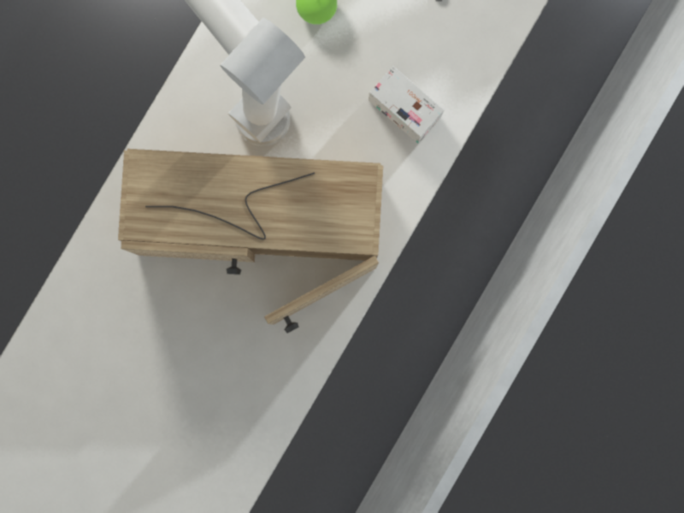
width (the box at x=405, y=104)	0.07 meters.
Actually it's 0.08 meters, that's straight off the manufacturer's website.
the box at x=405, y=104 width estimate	0.08 meters.
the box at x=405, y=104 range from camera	2.41 meters.
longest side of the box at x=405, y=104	0.13 meters.
